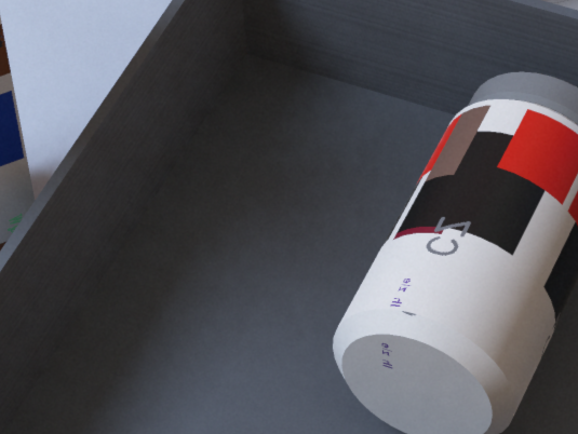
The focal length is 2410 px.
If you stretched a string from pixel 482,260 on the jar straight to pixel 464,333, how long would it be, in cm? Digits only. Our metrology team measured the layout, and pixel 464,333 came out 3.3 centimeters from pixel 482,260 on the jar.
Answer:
3.3
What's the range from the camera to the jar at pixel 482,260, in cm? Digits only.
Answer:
89.1
